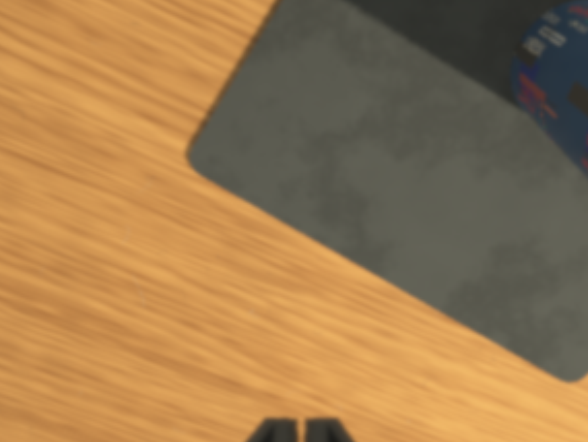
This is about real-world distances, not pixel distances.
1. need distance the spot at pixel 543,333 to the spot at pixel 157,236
about 9.7 in
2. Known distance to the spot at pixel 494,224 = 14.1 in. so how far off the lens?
14.1 in
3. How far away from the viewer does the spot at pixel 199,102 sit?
about 13.1 in
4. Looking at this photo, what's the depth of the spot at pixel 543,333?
about 15.5 in
